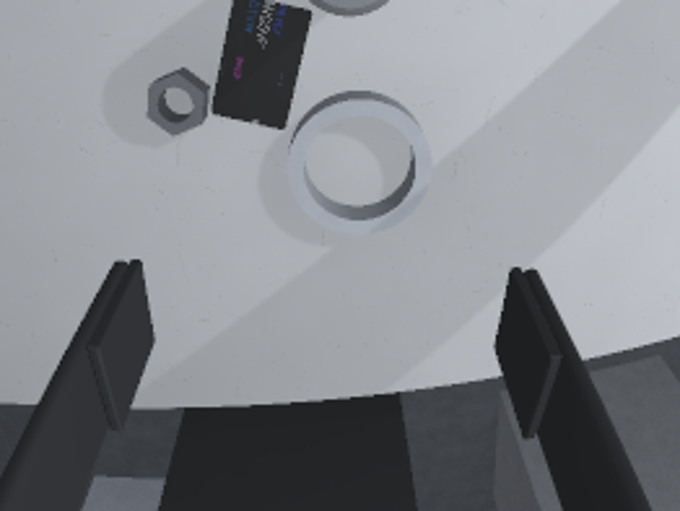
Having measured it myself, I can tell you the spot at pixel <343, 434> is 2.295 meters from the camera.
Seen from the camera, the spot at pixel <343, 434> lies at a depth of 2.295 meters.
